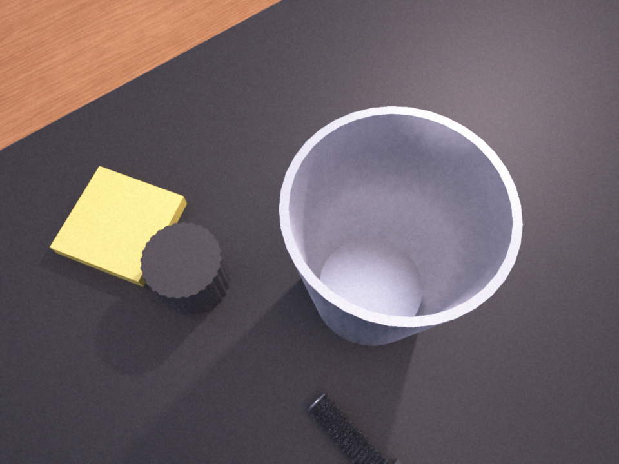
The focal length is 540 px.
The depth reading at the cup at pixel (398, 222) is 10 inches.
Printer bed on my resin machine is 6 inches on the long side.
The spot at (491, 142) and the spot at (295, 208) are 6 inches apart.
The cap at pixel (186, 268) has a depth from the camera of 9 inches.
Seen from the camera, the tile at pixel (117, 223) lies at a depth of 10 inches.
